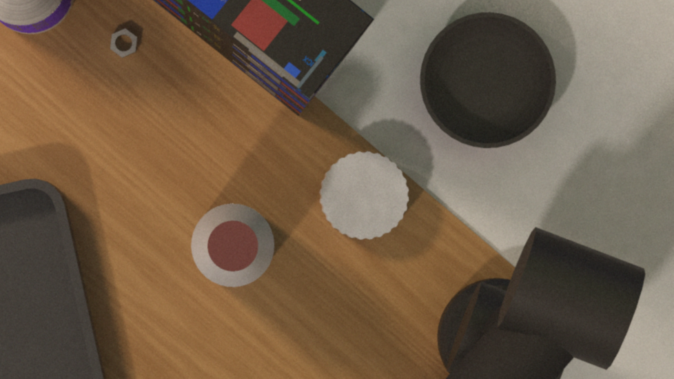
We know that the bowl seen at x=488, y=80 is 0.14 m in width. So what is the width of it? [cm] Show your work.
True size = 14.0 cm, as given
Answer: 14.0 cm
